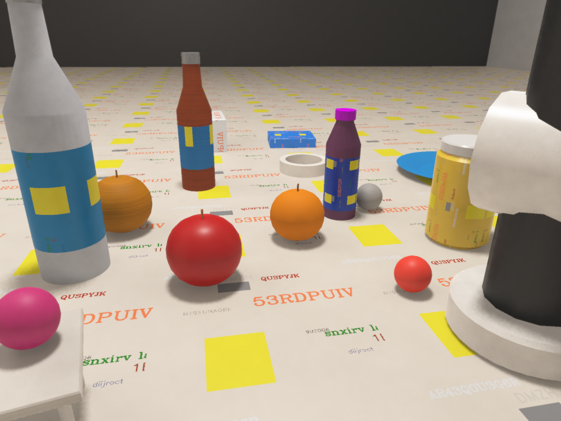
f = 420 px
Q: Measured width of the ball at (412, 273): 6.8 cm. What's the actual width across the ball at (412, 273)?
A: 6.8 cm wide.
